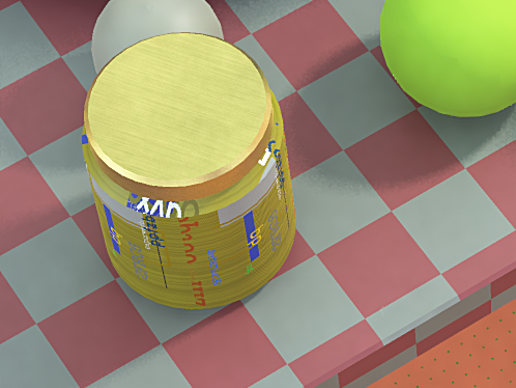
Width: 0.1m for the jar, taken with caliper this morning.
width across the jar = 0.1m.
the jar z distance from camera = 1.334m.
